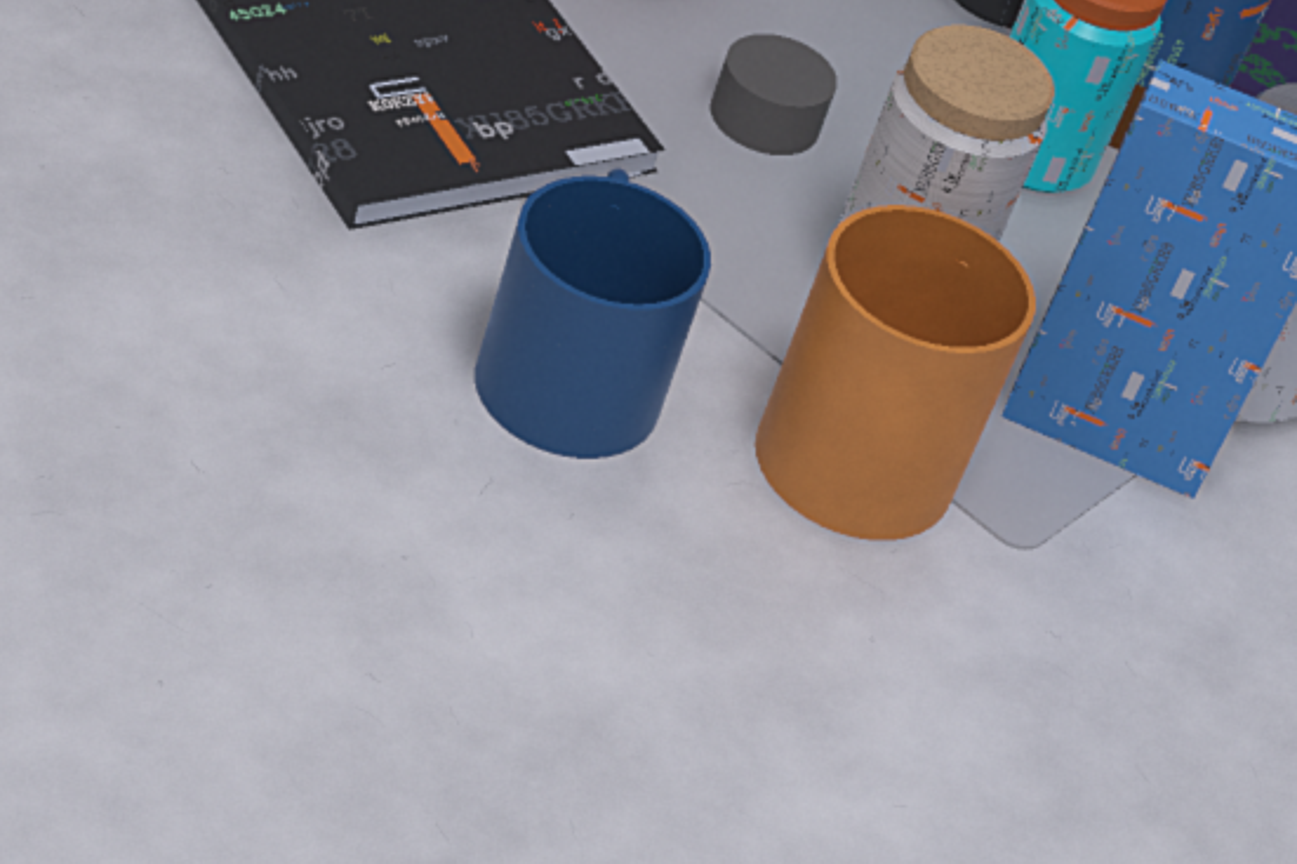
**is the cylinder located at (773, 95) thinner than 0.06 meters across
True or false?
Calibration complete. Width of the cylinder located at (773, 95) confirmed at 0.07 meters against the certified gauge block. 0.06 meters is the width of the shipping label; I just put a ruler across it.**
False.

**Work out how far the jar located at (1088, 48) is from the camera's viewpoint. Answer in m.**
1.84 meters.

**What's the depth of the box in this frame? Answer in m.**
1.67 meters.

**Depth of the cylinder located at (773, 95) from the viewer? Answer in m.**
1.87 meters.

